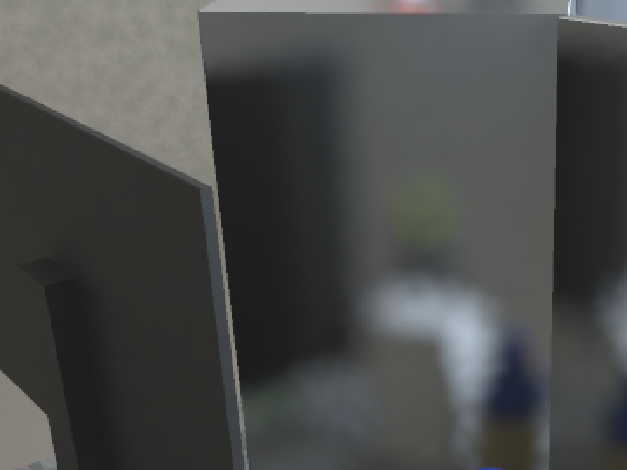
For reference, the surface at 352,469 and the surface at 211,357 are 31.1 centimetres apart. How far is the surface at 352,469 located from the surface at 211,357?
Taking depth into account, the surface at 352,469 and the surface at 211,357 are 31.1 centimetres apart.

